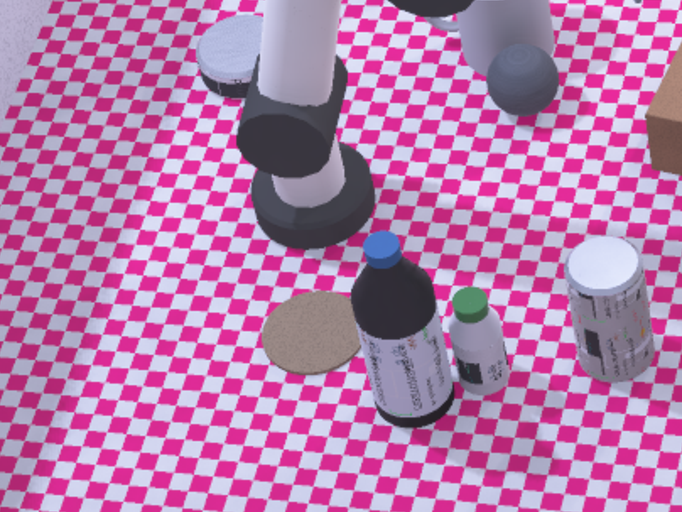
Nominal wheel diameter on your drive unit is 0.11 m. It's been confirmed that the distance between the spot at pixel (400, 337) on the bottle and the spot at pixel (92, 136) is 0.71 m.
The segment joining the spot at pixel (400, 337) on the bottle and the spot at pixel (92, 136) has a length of 0.71 m.
